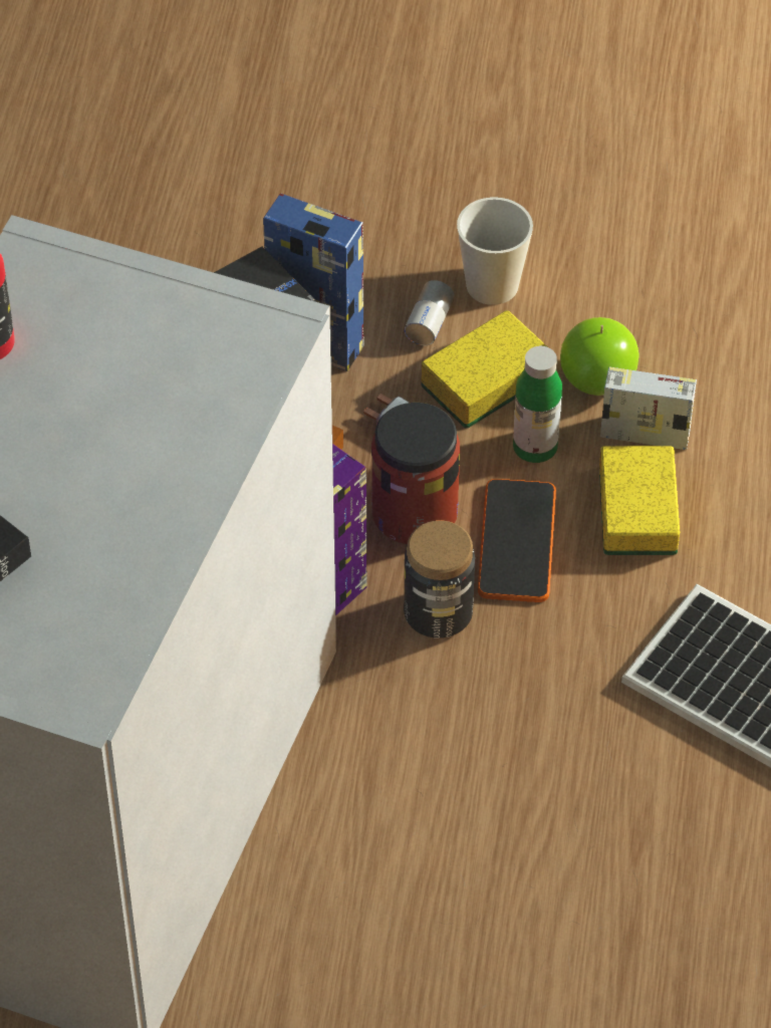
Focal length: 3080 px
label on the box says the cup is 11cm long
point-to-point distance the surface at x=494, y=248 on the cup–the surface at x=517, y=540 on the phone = 37cm
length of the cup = 11cm
